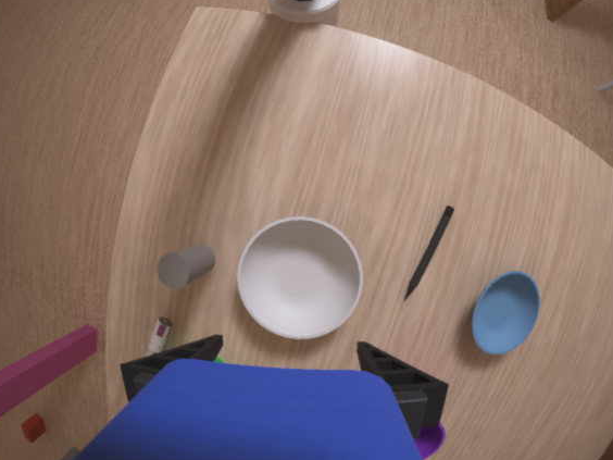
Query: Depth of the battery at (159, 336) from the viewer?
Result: 301 mm.
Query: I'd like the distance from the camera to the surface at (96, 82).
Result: 1217 mm.
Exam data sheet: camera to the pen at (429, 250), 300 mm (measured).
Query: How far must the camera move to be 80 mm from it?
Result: 220 mm.
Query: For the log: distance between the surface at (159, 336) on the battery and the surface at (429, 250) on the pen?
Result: 322 mm.
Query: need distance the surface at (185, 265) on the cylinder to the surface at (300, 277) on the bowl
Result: 121 mm.
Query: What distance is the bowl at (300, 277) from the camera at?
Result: 311 mm.
